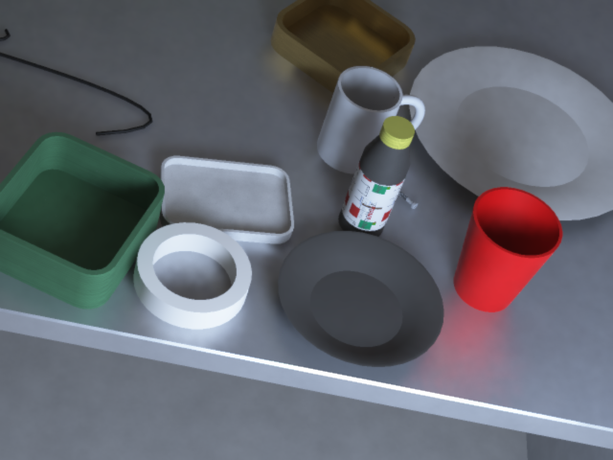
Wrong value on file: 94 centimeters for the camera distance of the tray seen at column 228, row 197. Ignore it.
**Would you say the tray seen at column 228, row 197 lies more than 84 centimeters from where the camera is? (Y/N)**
Y

